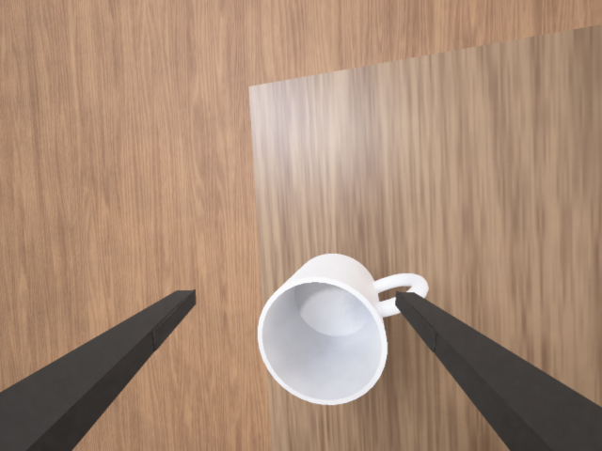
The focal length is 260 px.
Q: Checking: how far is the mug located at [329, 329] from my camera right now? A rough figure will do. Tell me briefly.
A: Maybe 25cm.
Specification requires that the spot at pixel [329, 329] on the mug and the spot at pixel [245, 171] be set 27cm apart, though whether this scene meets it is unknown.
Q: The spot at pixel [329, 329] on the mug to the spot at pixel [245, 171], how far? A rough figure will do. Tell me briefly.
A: Looks like 18cm.
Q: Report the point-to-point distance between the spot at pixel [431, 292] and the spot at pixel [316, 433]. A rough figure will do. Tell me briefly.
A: Close to 19cm.
